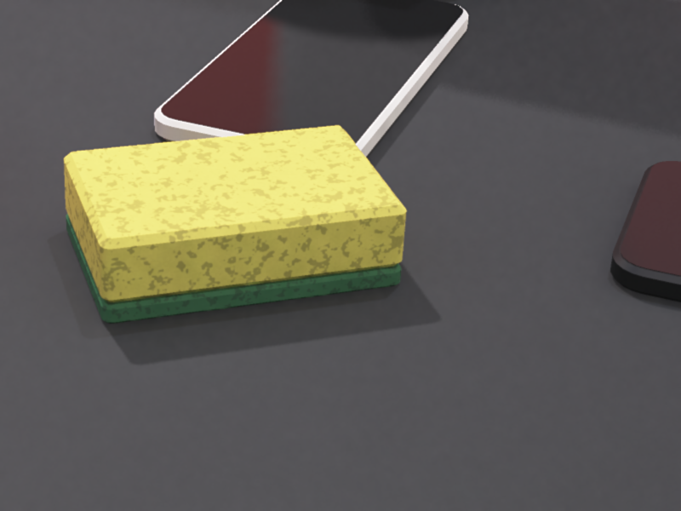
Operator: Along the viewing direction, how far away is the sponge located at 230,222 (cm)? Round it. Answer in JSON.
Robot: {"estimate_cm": 42}
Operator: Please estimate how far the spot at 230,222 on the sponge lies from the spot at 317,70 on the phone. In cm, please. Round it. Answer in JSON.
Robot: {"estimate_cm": 15}
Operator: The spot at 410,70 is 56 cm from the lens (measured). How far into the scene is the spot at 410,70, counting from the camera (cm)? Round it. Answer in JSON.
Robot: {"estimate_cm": 56}
